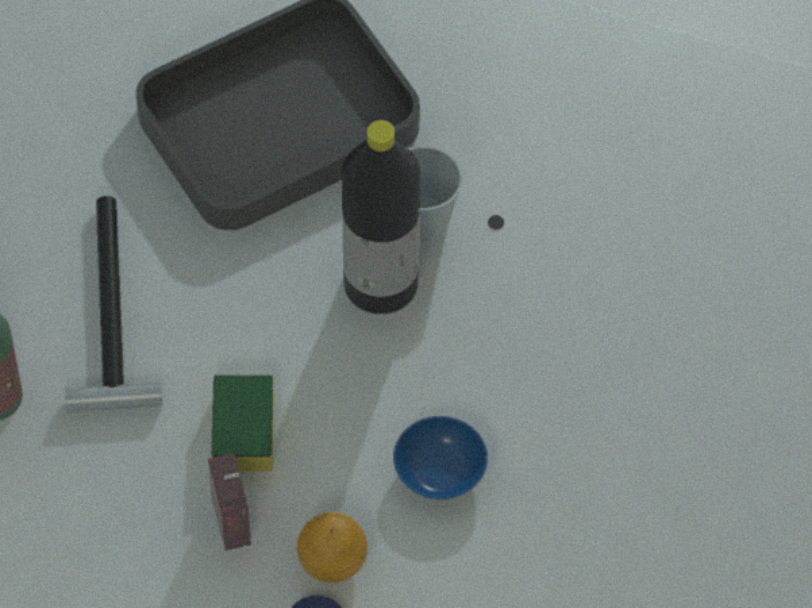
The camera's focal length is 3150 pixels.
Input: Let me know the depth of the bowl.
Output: Looks like 3.58 m.
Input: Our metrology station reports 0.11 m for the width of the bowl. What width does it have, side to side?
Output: Based on your figure, 0.11 m.
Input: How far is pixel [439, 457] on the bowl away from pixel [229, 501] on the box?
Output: It comes to 0.28 m.
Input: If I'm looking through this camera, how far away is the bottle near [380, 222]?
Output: The camera is 3.68 m from the bottle near [380, 222].
